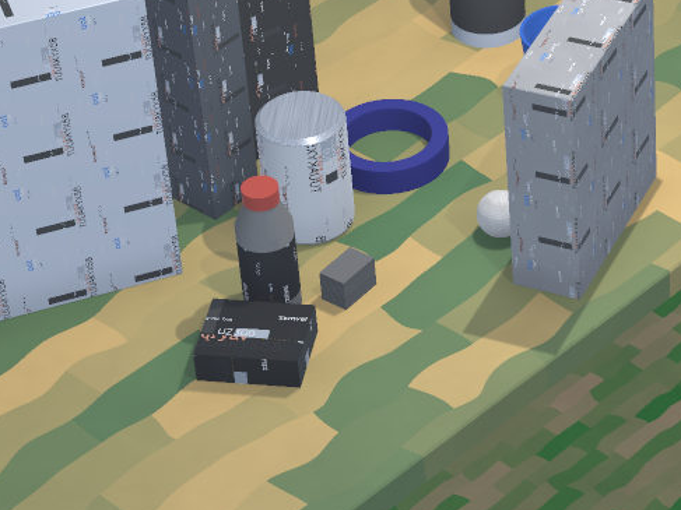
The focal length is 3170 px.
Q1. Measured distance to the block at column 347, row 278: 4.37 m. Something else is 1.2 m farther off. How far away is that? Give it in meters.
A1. 5.57

